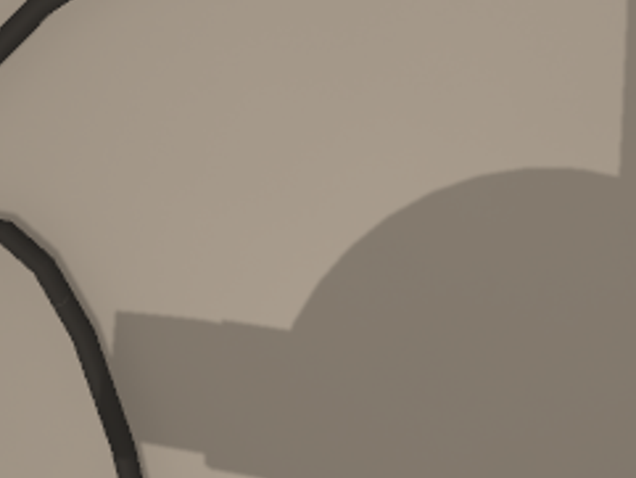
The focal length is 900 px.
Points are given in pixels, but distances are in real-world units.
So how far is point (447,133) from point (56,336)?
7.4 cm

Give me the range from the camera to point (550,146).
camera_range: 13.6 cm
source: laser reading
13.6 cm

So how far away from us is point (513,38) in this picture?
13.4 cm

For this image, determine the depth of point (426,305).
14.3 cm

